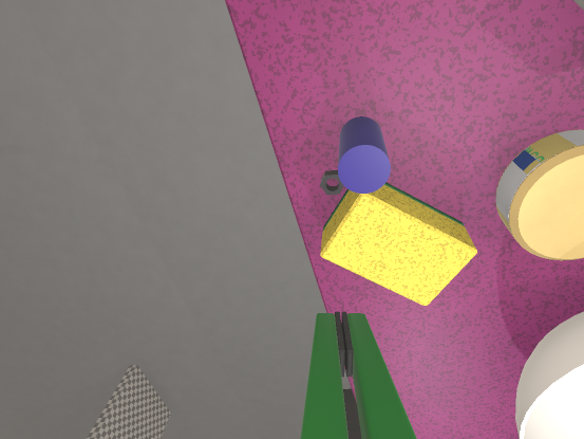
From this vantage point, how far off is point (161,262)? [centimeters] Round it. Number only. 155
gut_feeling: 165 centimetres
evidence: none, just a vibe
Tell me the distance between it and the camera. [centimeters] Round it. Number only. 155
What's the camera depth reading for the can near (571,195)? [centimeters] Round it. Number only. 23
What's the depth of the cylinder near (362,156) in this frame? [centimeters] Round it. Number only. 21
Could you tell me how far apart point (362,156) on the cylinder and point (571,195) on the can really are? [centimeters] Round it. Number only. 14
